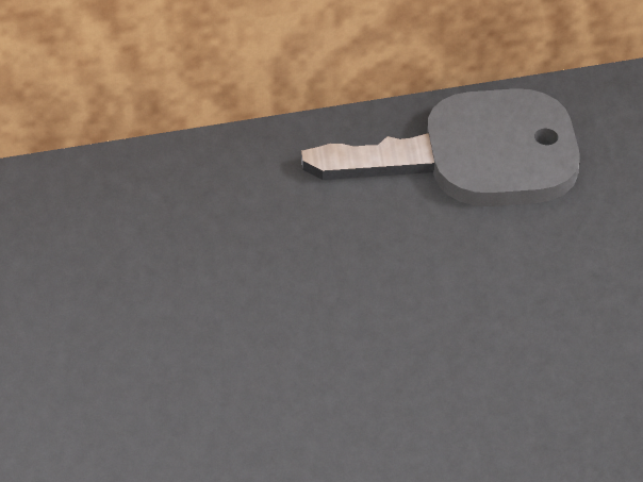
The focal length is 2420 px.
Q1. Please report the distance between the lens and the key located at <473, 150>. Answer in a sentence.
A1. The depth is 40 cm.

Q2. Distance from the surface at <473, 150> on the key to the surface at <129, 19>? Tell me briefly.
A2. About 6 cm, straight-line.

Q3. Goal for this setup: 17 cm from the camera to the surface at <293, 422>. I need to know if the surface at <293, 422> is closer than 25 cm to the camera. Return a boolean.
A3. False

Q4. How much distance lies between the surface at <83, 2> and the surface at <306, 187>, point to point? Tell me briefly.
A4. Around 5 cm.

